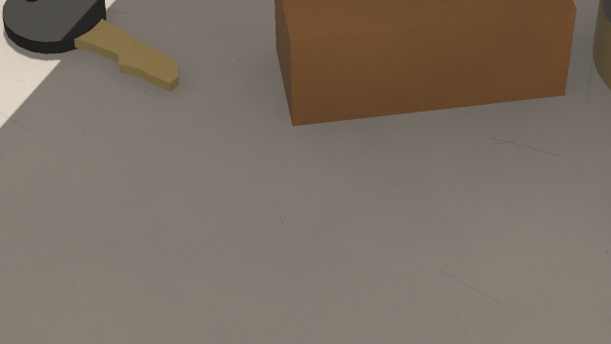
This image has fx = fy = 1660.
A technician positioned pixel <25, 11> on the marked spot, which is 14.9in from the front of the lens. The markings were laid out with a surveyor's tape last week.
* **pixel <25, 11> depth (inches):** 14.9
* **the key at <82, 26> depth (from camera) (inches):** 14.8
